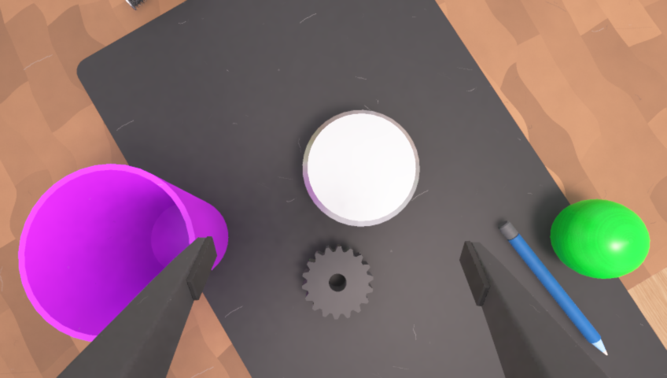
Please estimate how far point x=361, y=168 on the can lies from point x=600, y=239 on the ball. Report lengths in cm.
16.4
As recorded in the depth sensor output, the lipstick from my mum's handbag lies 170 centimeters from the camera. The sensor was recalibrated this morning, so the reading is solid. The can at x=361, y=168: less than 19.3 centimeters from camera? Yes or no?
no
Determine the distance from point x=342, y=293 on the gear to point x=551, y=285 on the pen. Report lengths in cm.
16.2
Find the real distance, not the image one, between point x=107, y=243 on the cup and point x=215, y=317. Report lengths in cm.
9.8
